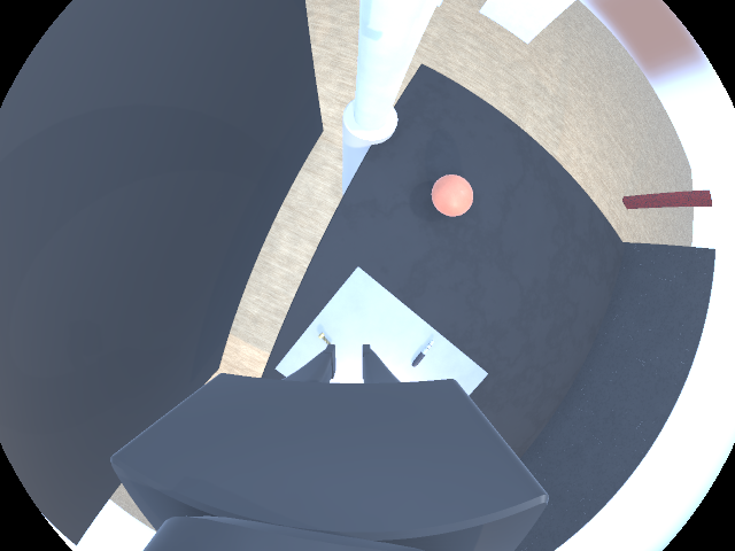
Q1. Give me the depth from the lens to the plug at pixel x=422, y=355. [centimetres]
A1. 41.7 cm

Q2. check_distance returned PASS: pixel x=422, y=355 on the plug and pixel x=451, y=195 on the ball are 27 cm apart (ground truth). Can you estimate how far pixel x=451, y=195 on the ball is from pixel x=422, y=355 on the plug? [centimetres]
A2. 27 cm

